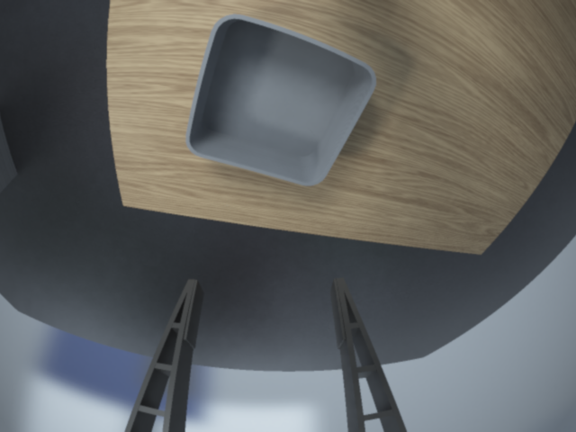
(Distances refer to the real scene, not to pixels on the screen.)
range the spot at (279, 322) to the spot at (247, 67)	238 centimetres
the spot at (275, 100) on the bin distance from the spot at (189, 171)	18.3 centimetres
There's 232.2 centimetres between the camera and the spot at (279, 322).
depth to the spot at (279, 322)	232.2 centimetres
